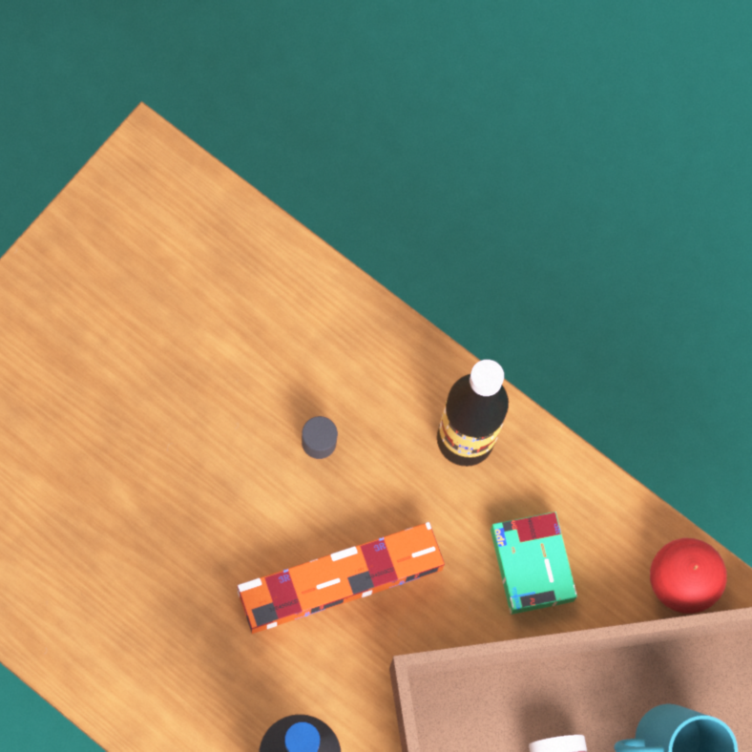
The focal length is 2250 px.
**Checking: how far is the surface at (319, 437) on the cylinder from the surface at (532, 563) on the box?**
about 0.25 m

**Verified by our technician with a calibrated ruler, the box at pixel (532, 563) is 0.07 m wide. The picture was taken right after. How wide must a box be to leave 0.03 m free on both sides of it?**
0.13 m

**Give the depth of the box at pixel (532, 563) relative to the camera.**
about 2.35 m

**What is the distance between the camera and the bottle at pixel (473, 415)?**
about 2.25 m

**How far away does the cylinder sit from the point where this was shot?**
about 2.38 m

